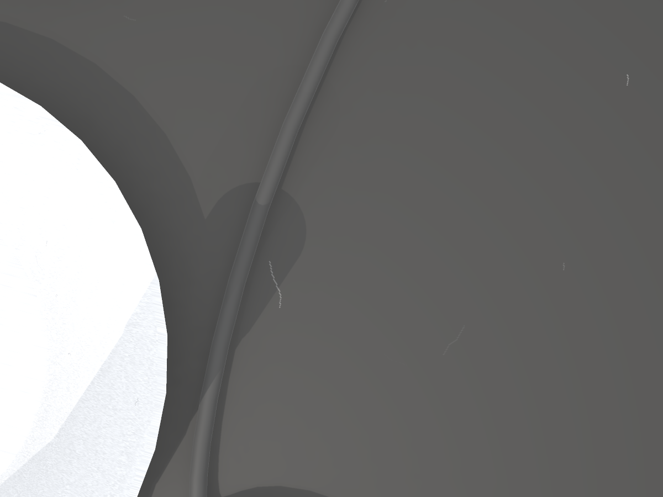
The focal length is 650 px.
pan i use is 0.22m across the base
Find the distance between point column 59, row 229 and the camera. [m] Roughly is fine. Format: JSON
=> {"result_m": 0.23}
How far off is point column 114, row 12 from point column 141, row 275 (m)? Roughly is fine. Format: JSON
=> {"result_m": 0.11}
